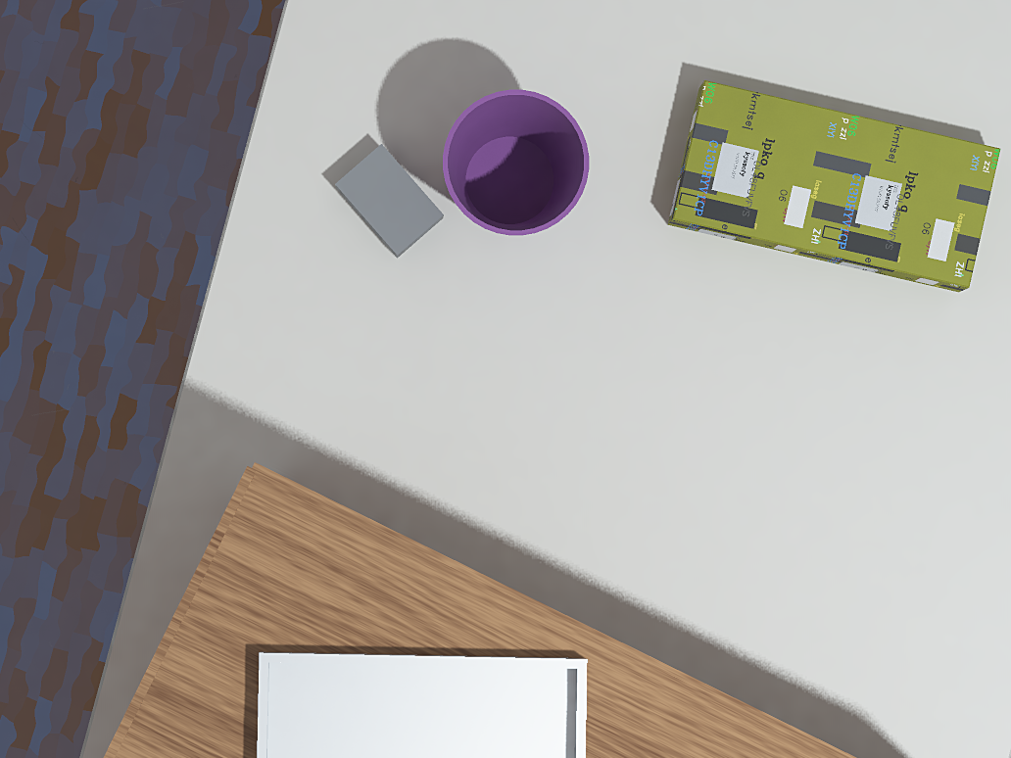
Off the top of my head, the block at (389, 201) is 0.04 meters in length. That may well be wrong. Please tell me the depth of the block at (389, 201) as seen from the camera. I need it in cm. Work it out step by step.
Real size ≈ 5.8 cm
Opposite edges: (358, 165), (420, 236)
Size in pixels = sqrt((420 - 358)^2 + (236 - 165)^2) = 94 px
Focal length ≈ 3300 px
Distance = focal length * real size / size in pixels = 3300 * 5.8 / 94 = 203.6 cm
